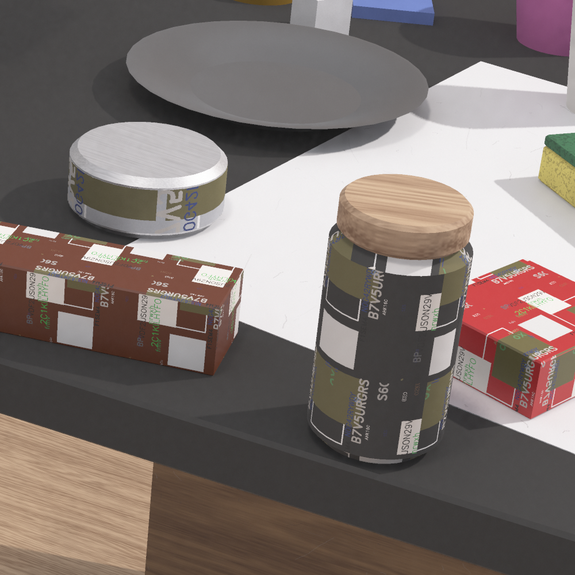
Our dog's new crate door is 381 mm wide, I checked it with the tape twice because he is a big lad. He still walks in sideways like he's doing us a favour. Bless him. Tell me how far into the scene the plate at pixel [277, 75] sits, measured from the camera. 1156 mm
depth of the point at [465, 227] 713 mm
